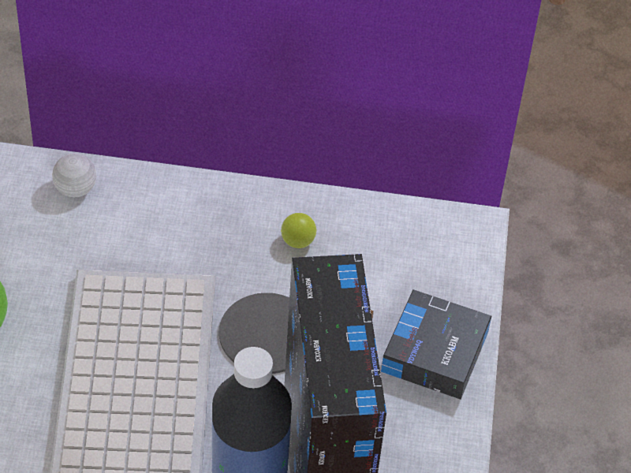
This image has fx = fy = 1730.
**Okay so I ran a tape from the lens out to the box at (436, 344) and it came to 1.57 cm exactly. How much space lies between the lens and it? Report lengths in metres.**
Roughly 1.57 meters. The 1.57 cm figure must have the wrong number or unit.

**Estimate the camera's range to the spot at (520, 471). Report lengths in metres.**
The spot at (520, 471) sits about 2.33 meters away.

